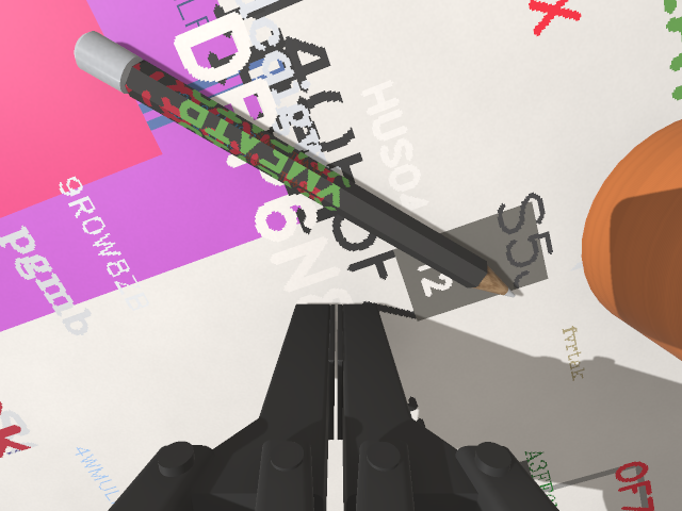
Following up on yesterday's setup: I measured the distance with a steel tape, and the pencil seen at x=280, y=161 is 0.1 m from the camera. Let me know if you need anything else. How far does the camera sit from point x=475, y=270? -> 0.11 m
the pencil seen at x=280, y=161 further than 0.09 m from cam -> Yes
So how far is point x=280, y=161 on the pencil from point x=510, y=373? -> 0.101 m
